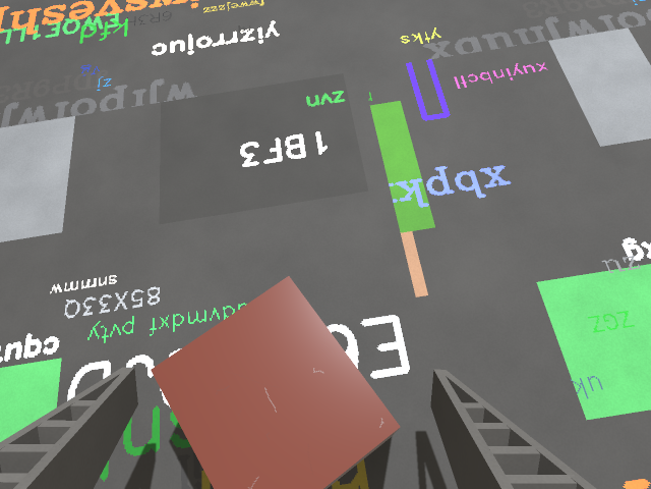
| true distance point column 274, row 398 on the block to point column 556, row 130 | 8 inches |
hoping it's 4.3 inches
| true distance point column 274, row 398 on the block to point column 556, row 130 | 8 inches |
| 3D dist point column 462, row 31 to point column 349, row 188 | 5.1 inches |
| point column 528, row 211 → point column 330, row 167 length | 4 inches |
